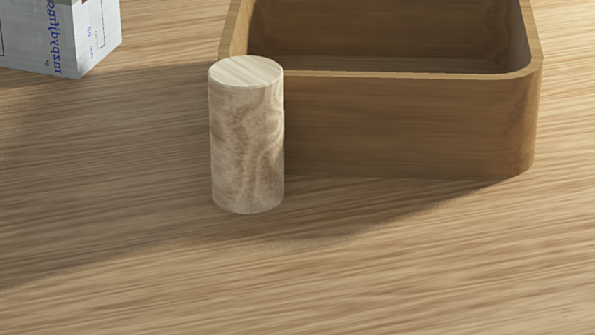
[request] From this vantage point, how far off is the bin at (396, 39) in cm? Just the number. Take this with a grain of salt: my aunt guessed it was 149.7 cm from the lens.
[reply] 86.7
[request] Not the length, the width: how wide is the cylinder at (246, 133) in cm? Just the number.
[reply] 3.9
